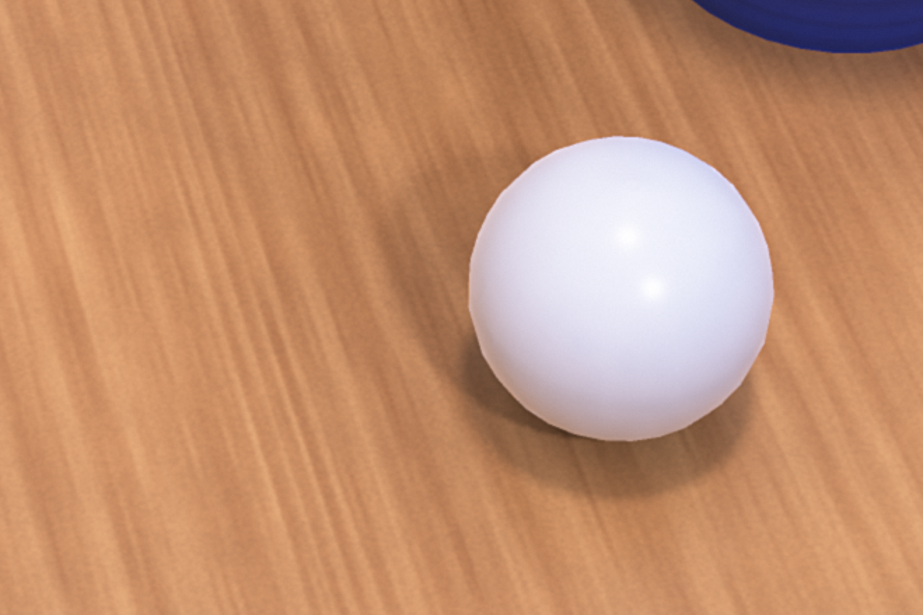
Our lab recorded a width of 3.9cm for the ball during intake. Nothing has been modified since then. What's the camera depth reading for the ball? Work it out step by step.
True span ≈ 3.9 cm (as stated)
Edges: (469, 289), (772, 289)
Apparent span = 772 - 469 = 303 px
Focal length ≈ 3450 px
Distance = focal length · true span / apparent span = 3450 · 3.9 / 303 = 44.4 cm
